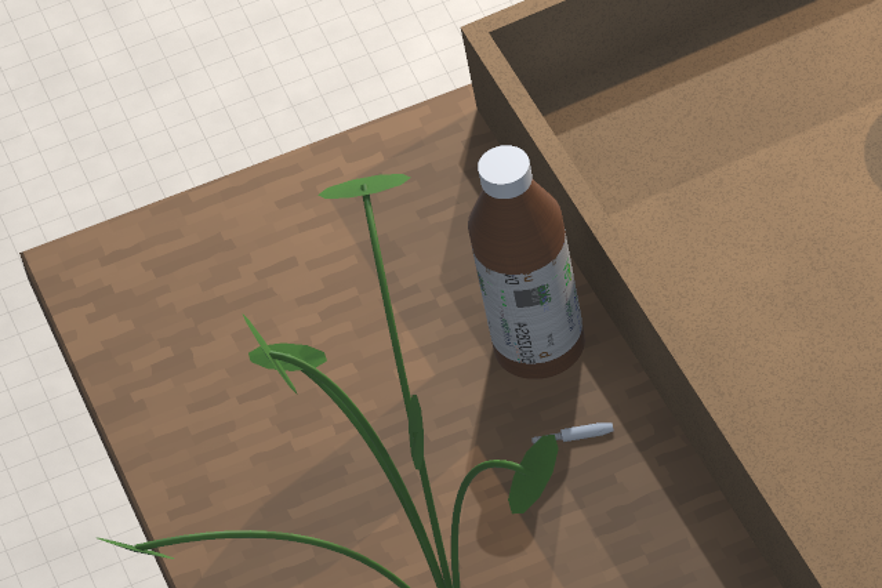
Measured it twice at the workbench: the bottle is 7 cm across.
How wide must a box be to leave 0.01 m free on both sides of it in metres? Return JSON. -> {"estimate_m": 0.09}
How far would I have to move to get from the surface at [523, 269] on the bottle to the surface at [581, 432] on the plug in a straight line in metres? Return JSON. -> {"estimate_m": 0.14}
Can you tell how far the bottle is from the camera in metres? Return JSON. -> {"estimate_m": 3.6}
